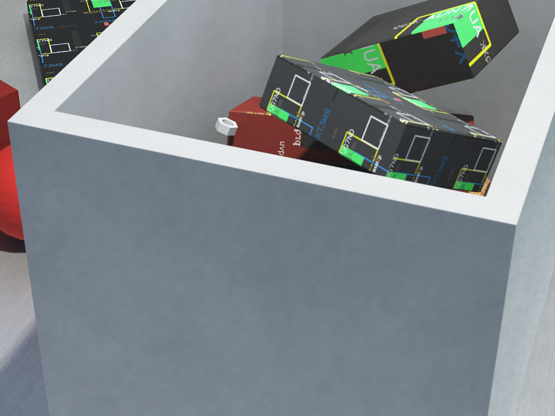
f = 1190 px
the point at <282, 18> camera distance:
28.8 inches
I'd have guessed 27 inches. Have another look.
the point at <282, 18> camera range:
28.8 inches
